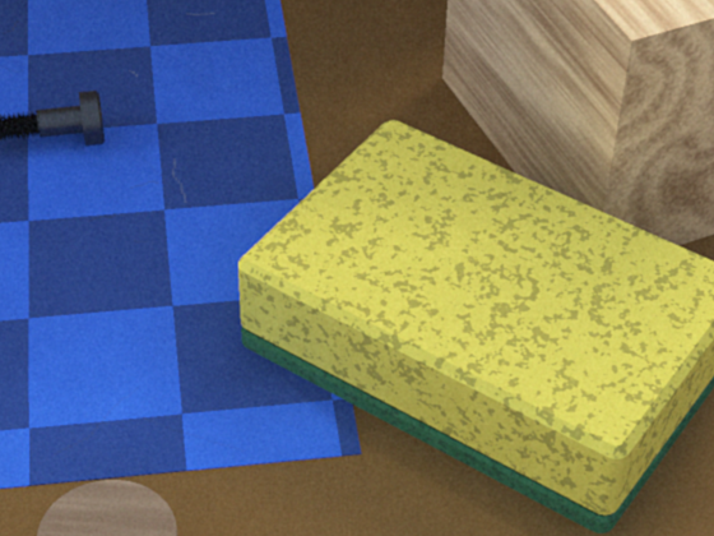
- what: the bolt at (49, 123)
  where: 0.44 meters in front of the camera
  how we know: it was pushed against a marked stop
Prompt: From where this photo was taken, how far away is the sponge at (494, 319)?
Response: About 0.366 meters

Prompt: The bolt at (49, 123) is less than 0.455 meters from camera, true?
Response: Yes

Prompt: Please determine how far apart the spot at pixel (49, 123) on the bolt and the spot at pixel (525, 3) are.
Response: About 0.129 meters

